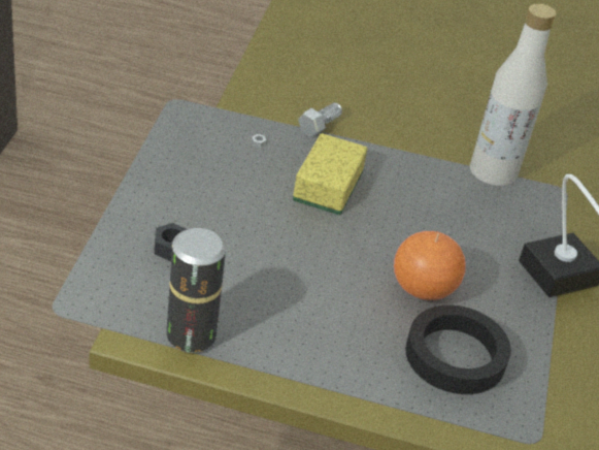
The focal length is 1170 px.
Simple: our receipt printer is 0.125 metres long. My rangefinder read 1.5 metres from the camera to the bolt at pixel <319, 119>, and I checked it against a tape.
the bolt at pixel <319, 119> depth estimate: 1.5 metres.
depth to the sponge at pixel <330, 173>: 1.399 metres.
